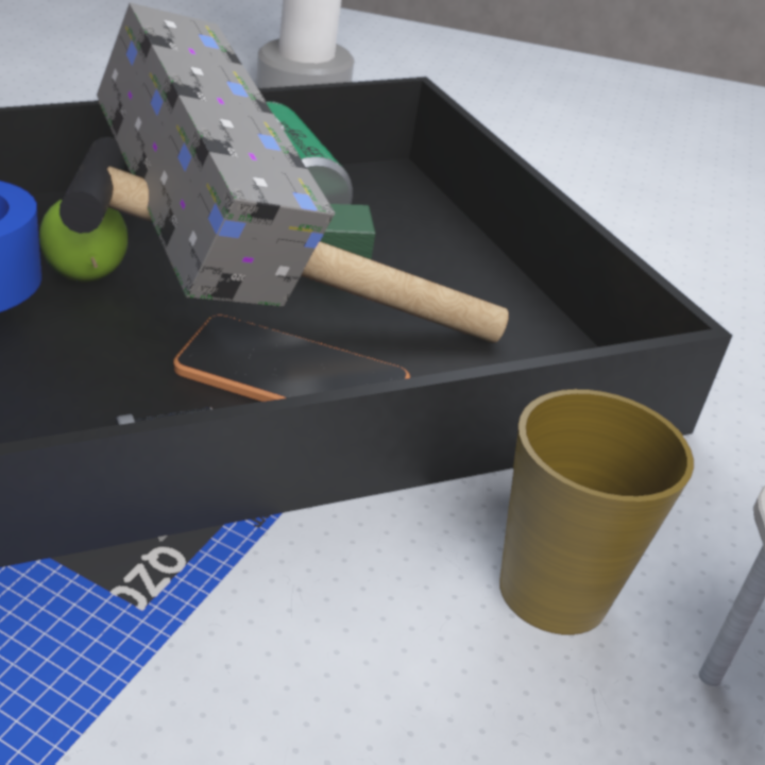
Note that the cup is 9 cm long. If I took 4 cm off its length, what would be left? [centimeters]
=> 5 cm
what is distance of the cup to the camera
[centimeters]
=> Approx. 37 cm
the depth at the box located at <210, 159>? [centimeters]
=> Approx. 47 cm
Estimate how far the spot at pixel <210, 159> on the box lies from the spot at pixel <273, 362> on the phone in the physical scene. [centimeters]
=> Approx. 11 cm
